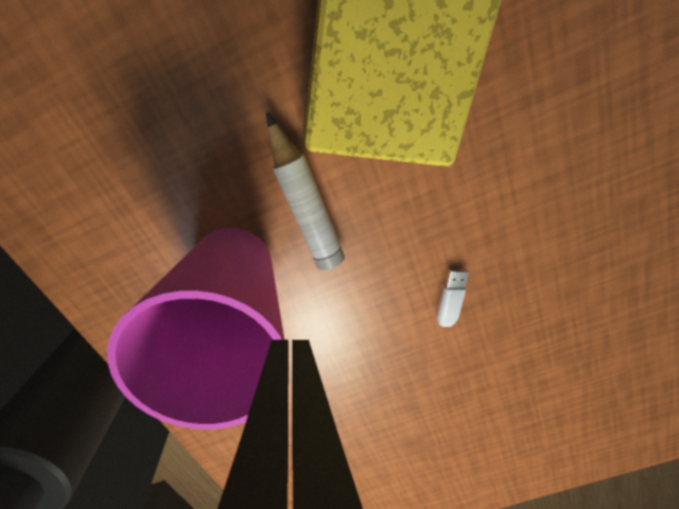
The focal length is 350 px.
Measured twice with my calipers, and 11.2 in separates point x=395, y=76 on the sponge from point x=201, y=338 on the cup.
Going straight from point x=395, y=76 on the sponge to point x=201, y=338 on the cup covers 11.2 in.
